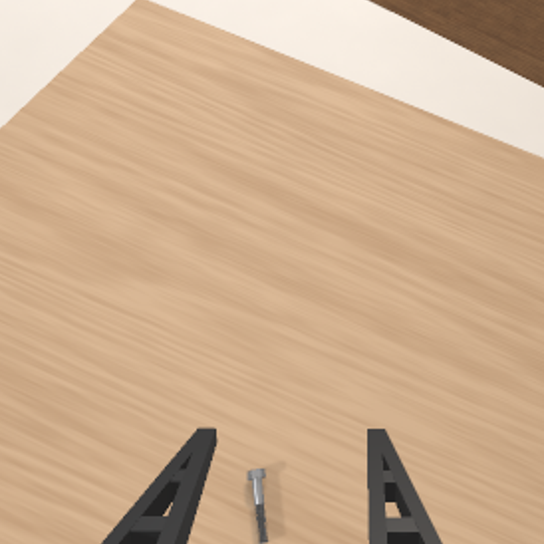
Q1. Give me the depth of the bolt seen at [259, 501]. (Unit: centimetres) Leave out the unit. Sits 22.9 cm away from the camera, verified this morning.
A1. 22.9

